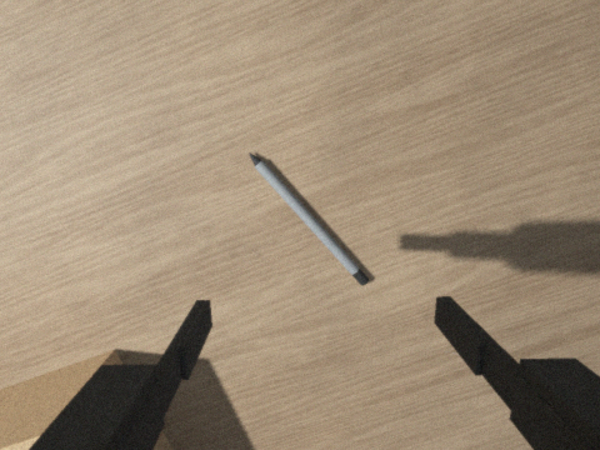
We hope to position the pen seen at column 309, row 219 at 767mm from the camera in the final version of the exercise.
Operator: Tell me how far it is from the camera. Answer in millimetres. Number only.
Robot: 211
